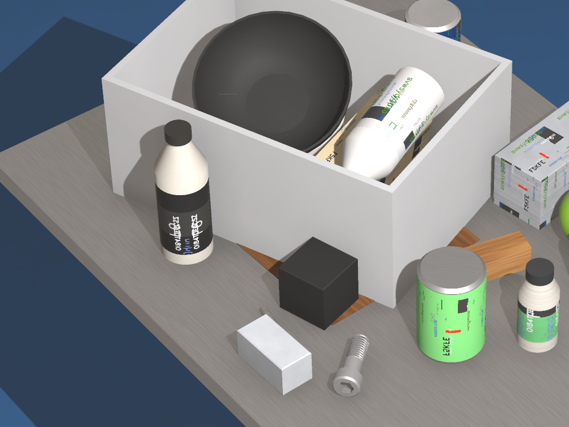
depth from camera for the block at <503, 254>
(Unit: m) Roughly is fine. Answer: Estimated at 2.9 m.
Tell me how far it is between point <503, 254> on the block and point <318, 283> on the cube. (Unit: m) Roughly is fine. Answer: That's roughly 0.2 m.
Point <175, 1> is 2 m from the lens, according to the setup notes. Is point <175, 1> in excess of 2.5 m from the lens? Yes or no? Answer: No.
